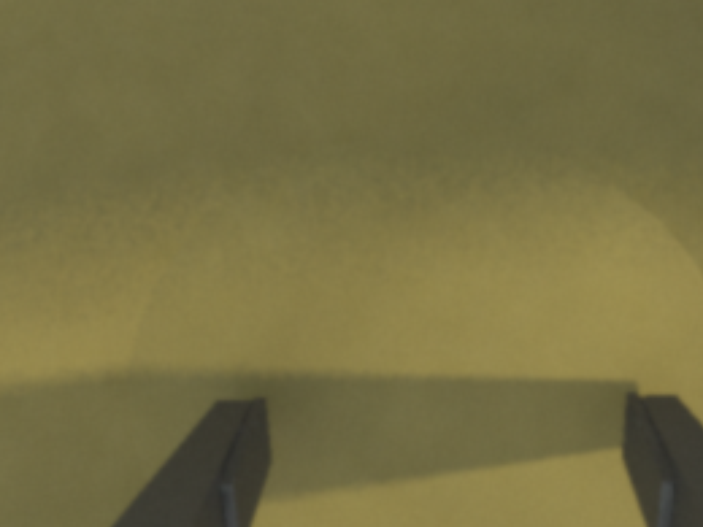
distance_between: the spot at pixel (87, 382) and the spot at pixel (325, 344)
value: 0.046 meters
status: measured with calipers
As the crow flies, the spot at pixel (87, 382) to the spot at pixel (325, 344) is 0.046 meters.
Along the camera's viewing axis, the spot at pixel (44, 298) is 0.164 meters out.
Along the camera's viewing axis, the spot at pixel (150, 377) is 0.176 meters out.
